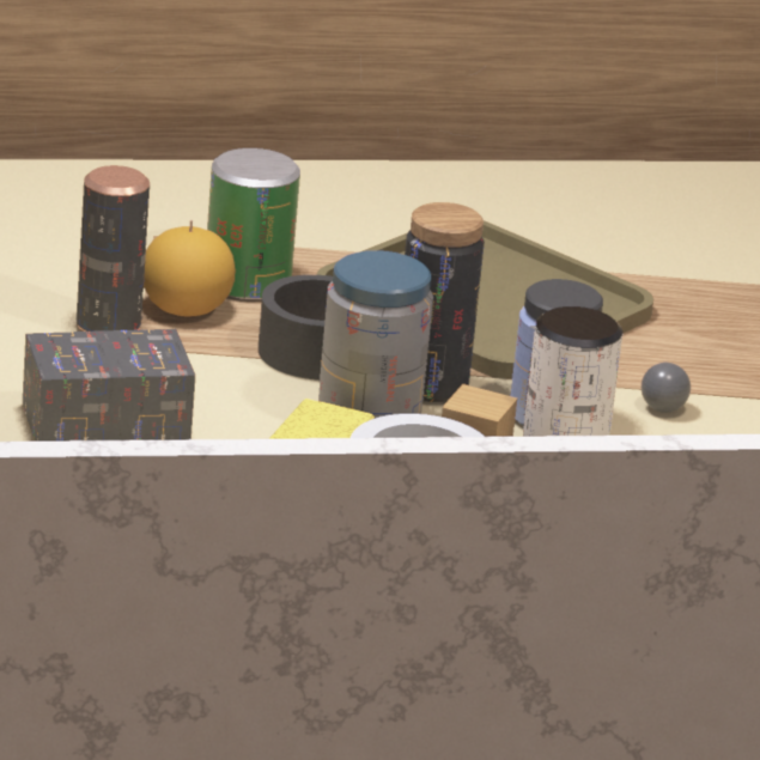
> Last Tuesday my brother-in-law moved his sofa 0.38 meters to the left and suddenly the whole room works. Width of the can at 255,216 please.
0.07 meters
